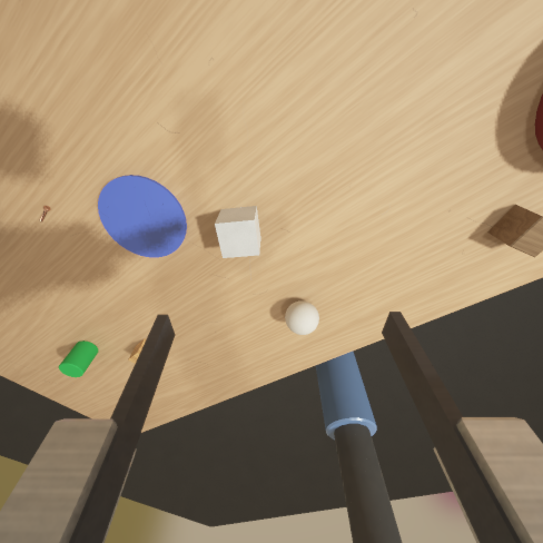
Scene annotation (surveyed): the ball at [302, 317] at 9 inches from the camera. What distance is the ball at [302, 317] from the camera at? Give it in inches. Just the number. 9
